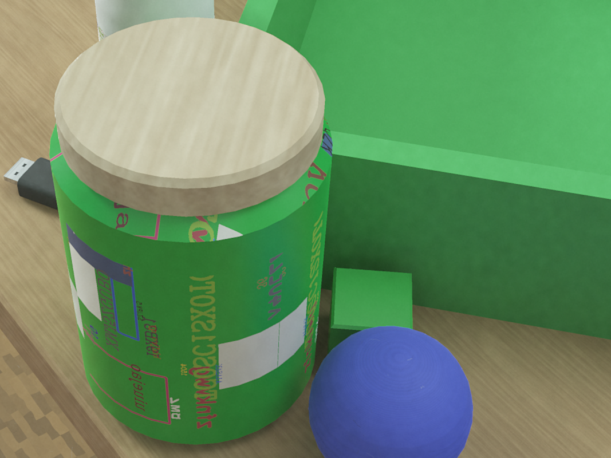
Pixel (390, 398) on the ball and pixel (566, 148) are 21.5 centimeters apart.
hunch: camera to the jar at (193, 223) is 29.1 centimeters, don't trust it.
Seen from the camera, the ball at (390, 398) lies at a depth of 34.6 centimeters.
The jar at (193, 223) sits 31.1 centimeters from the camera.
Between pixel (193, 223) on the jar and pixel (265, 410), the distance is 10.1 centimeters.
